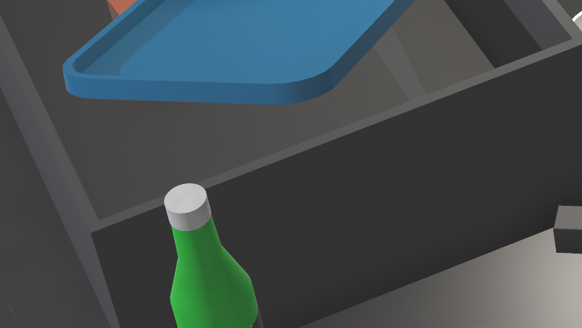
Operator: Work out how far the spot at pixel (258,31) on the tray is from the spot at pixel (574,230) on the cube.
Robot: 0.3 m
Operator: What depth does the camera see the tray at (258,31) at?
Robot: 1.93 m
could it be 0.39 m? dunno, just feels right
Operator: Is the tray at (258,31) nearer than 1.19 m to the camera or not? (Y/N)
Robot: N
